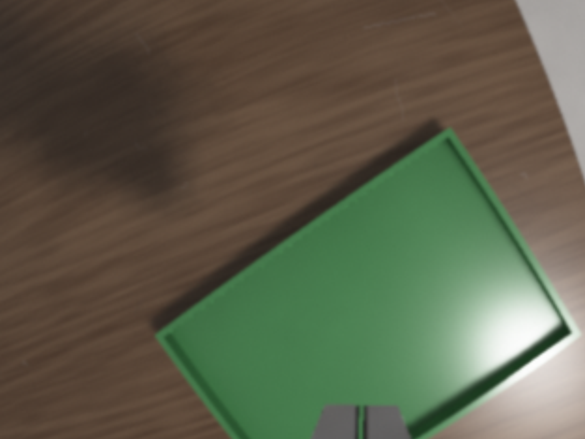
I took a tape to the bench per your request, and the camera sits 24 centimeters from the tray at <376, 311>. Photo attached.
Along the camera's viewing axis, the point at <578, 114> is 84.9 centimeters out.
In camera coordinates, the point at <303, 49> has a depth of 24.3 centimeters.
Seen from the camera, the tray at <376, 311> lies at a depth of 24 centimeters.
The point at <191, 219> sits 25.1 centimeters from the camera.
